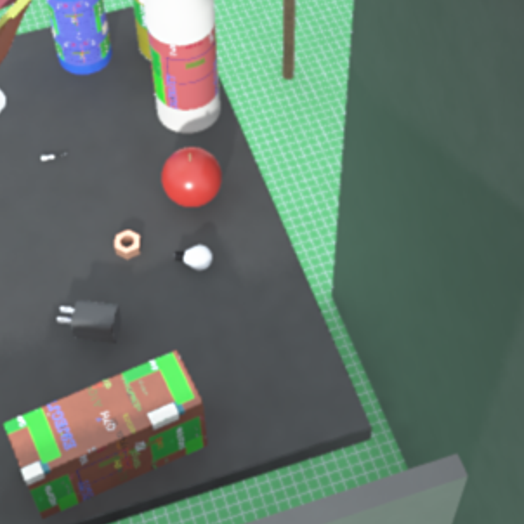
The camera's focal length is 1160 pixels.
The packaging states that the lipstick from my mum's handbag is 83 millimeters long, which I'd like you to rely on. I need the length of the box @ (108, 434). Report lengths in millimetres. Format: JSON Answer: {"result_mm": 170}
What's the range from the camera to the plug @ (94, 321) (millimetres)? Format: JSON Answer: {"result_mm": 1182}
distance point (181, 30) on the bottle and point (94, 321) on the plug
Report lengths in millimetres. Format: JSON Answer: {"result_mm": 323}
